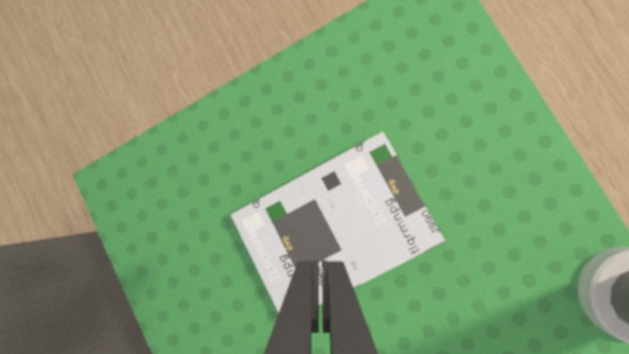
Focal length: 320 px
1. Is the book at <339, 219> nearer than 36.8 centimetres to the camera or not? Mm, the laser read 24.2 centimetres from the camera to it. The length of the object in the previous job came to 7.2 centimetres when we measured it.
Yep.
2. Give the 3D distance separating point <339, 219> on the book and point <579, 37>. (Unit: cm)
89.5
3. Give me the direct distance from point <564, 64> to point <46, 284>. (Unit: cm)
109.1
